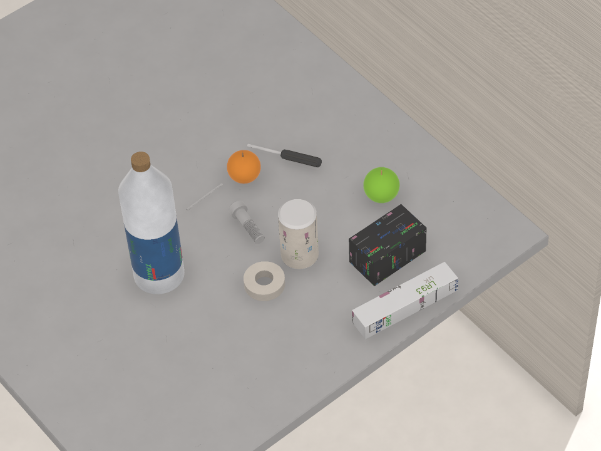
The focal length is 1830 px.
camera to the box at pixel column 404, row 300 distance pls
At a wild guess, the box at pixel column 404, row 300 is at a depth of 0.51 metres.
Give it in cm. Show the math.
Actual span ≈ 19.6 cm
Edge pixels: (355, 326), (454, 273)
Apparent span = √((454 - 355)² + (326 - 273)²) = 112 px
Distance from the camera = focal length × actual span / apparent span = 1830 × 19.6 / 112 = 320.2 cm
